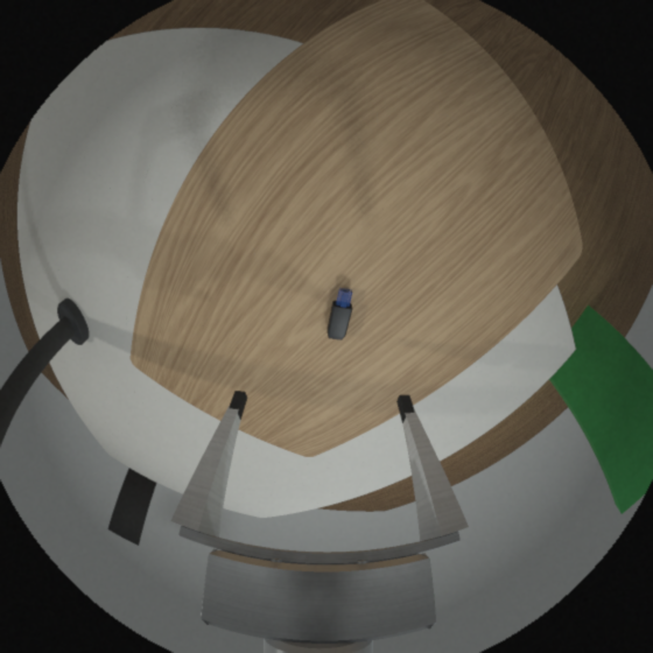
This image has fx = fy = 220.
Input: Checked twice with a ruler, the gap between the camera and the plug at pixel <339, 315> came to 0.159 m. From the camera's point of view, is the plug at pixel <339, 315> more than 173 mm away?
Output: no
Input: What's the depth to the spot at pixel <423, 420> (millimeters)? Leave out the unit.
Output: 259
